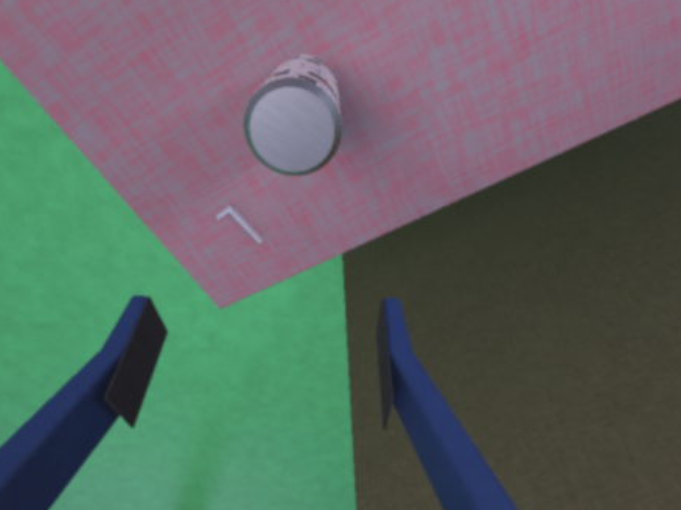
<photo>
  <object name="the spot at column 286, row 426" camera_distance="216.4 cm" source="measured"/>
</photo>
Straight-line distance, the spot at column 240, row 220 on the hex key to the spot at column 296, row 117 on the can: 21.9 cm.
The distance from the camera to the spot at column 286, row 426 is 216.4 cm.
